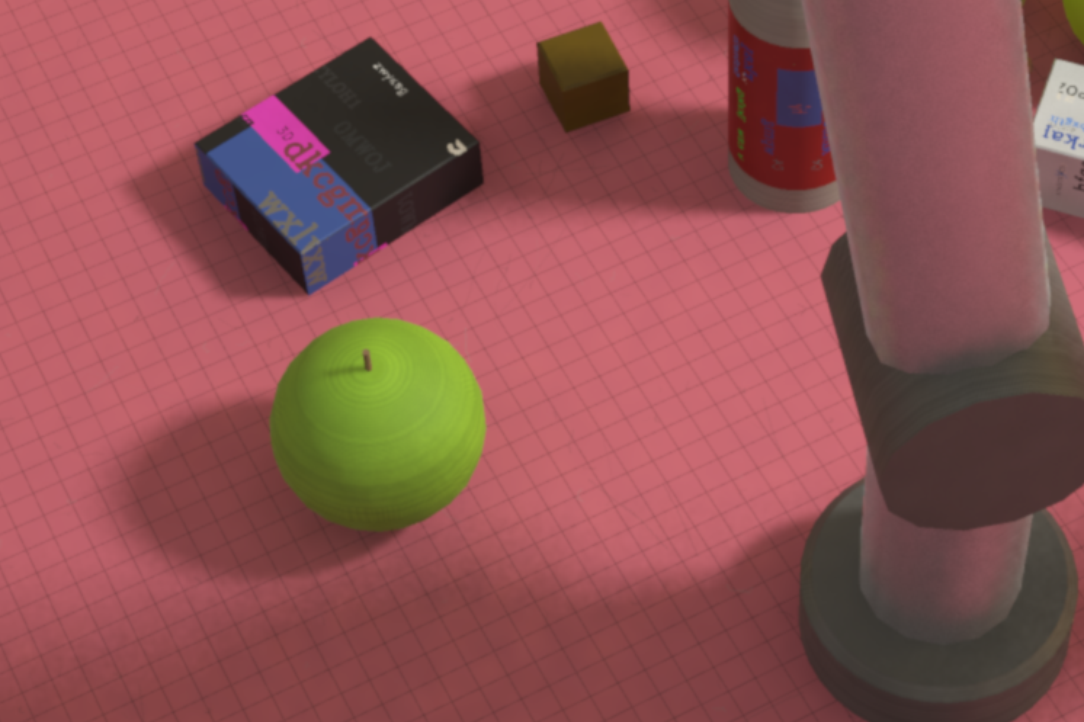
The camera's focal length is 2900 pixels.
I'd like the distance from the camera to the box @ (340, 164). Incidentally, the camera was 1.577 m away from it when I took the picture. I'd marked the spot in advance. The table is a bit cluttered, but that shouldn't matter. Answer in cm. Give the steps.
Depth ≈ 157.7 cm (your figure)
There's nothing to calculate: the depth is 157.7 cm.
